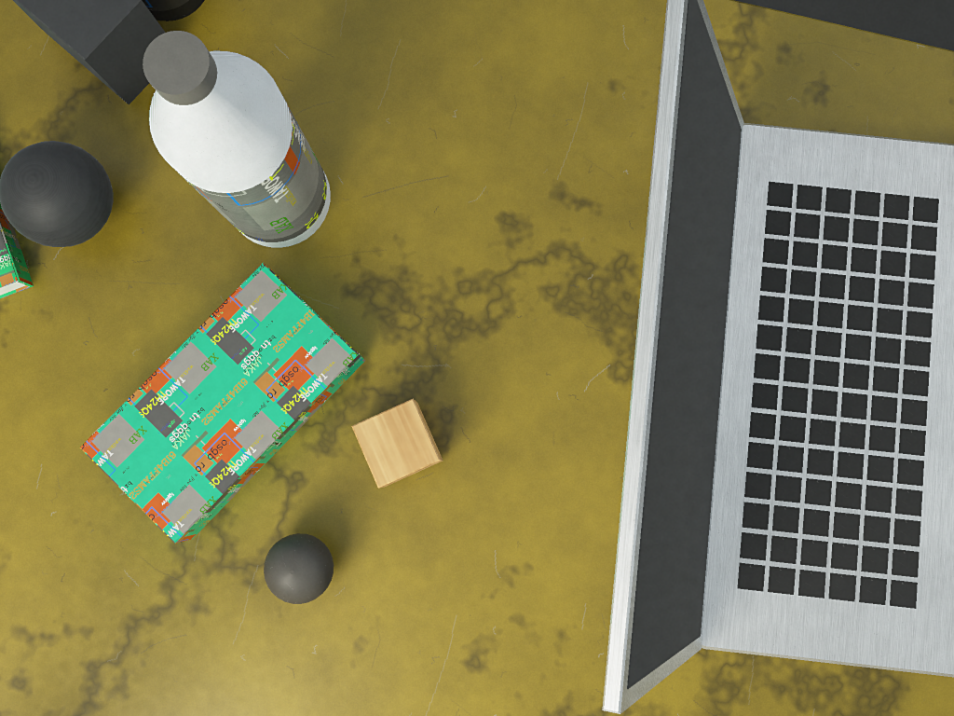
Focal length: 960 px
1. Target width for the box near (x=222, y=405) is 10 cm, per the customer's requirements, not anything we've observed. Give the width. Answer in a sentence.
Measured across, the box near (x=222, y=405) comes to 8.9 cm.
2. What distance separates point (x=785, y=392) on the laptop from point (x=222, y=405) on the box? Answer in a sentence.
As the crow flies, point (x=785, y=392) on the laptop to point (x=222, y=405) on the box is 35.5 cm.
